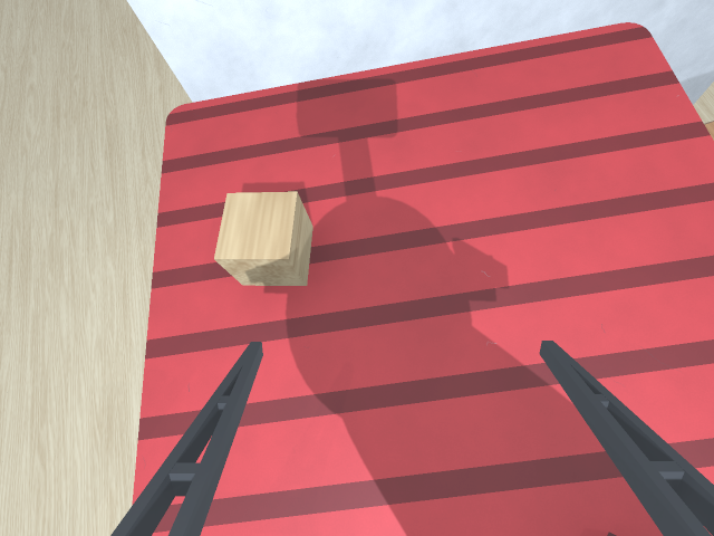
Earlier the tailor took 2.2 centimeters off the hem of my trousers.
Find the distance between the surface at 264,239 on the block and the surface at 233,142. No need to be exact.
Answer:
13 centimeters
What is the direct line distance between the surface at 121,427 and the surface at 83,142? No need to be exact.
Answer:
116 centimeters
